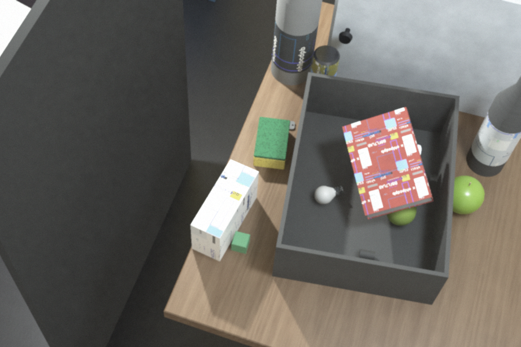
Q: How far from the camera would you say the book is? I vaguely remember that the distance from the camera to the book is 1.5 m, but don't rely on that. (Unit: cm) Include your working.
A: Real span ≈ 18.4 cm
Edges: (373, 117), (399, 210)
Apparent span = √((399 − 373)² + (210 − 117)²) = 97 px
Focal length ≈ 780 px
Distance from the camera = focal length × real span / apparent span = 780 × 18.4 / 97 = 148.0 cm
